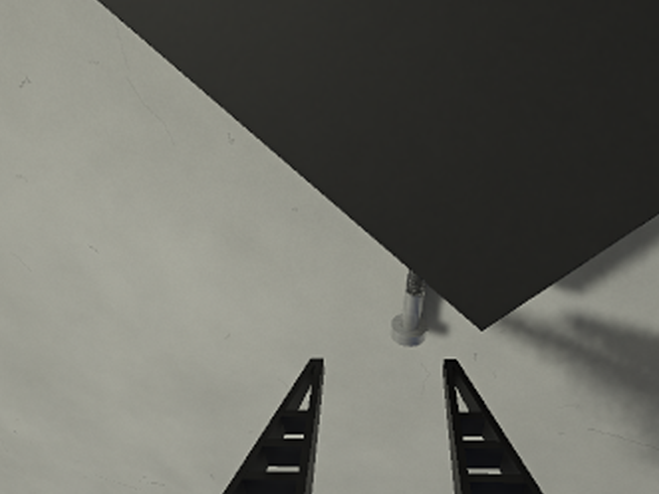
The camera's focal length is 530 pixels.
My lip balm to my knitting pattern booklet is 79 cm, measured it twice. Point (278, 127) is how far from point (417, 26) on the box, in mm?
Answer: ~34 mm
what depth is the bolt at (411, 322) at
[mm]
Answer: Looks like 158 mm.
